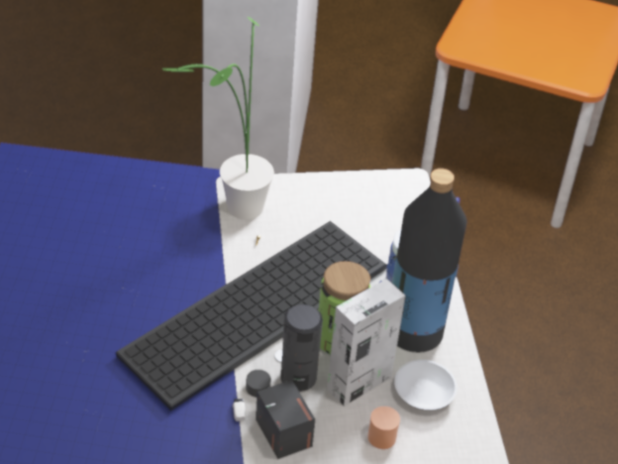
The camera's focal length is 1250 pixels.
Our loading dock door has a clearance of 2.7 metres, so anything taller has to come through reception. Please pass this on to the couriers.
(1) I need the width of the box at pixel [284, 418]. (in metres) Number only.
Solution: 0.07
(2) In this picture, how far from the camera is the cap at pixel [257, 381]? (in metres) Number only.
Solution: 1.78
